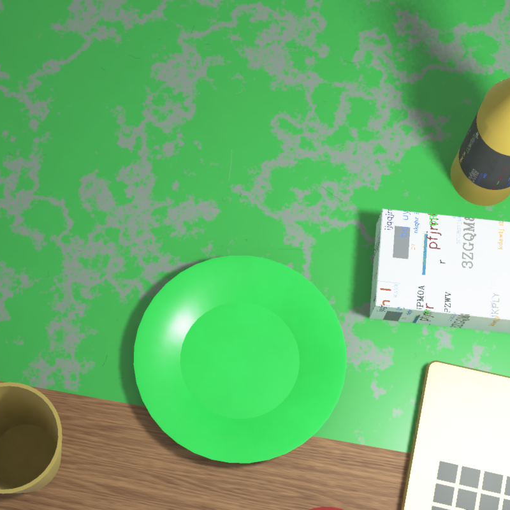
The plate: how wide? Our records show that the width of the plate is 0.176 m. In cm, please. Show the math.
Real size ≈ 17.6 cm (your figure)
So the width is 17.6 cm.
